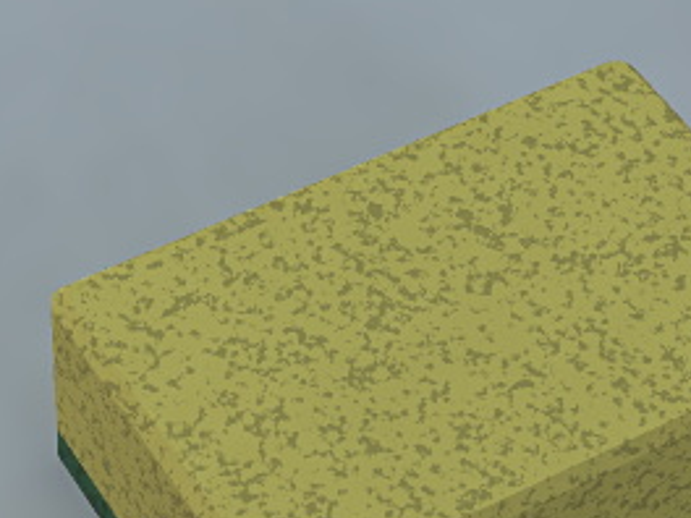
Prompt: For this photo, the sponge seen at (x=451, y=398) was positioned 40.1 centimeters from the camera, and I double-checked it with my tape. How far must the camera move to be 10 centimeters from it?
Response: That would be 30.1 centimeters.

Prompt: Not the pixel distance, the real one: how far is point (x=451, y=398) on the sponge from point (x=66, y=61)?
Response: 12.6 centimeters

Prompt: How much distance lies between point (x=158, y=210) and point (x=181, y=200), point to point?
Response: It comes to 0.5 centimeters.

